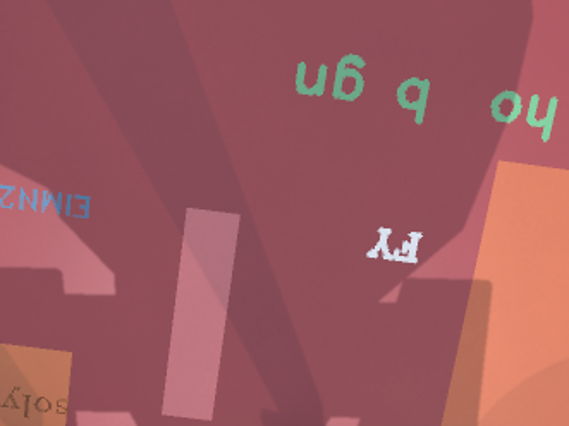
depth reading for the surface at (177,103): 0.151m
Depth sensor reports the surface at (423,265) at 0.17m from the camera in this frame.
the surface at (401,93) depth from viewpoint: 0.163m
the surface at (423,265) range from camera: 0.17m
